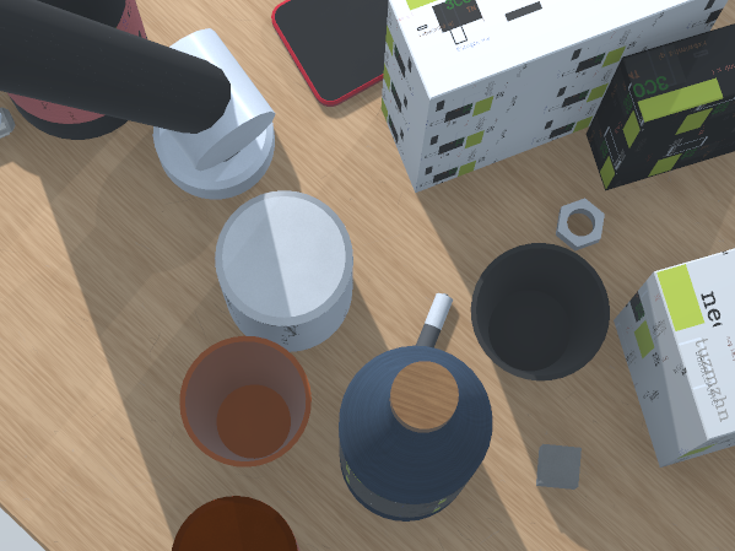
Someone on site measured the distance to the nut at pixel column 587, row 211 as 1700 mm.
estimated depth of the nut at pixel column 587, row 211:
1700 mm
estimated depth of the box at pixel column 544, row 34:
1428 mm
